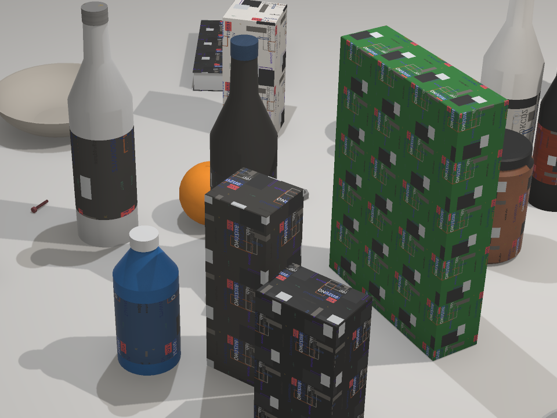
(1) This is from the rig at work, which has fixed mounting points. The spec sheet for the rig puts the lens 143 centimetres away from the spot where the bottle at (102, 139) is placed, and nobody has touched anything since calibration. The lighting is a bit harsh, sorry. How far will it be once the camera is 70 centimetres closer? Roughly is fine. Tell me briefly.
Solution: That comes to 73 centimetres.
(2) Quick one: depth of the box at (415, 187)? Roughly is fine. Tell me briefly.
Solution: In camera coordinates, the box at (415, 187) has a depth of 128 centimetres.
